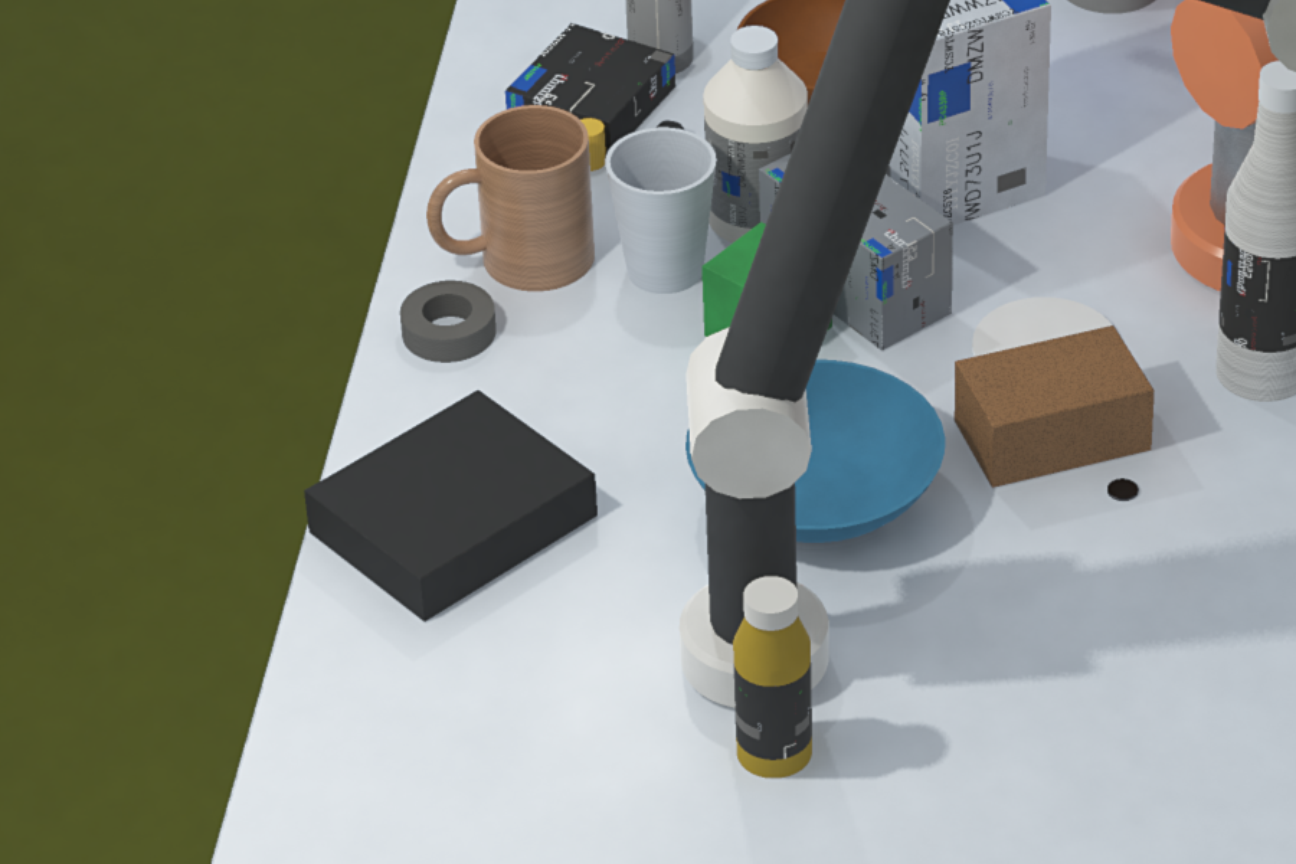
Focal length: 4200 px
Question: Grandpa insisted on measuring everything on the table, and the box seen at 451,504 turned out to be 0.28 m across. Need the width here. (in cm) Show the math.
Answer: Physical size = 28.0 cm, as given
No estimate is needed, so the answer is 28.0 cm.
